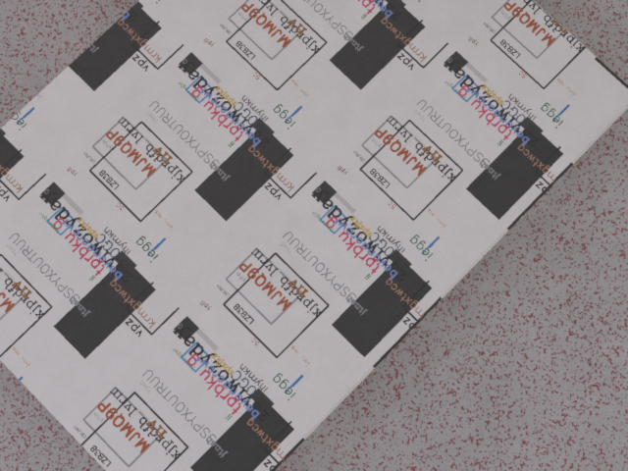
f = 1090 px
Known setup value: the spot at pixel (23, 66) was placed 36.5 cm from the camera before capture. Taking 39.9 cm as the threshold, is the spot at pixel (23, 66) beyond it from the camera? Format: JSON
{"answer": false}

